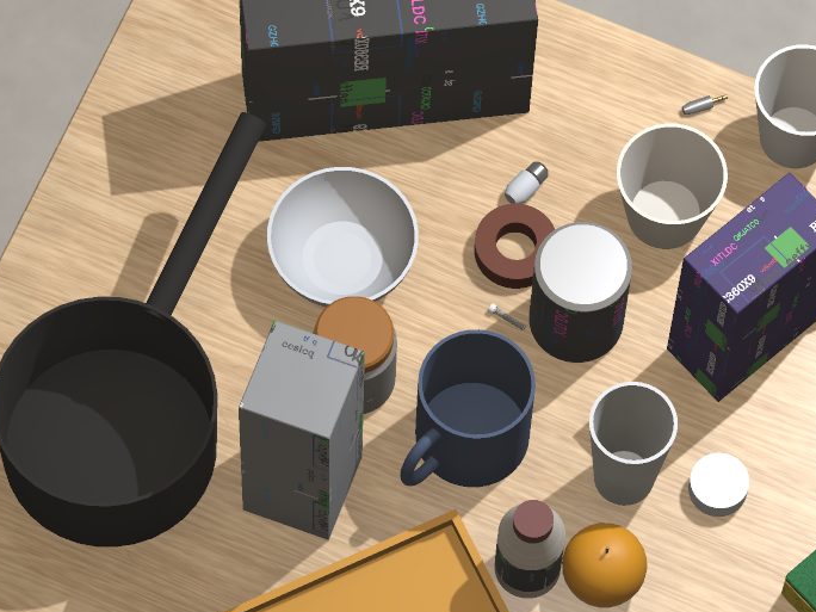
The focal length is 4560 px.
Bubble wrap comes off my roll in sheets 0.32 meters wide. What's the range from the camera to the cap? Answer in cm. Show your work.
Real size ≈ 4.6 cm
Endpoints: (688, 484), (748, 484)
Apparent size = 748 - 688 = 60 px
Distance from the camera = focal length × real size / apparent size = 4560 × 4.6 / 60 = 349.6 cm
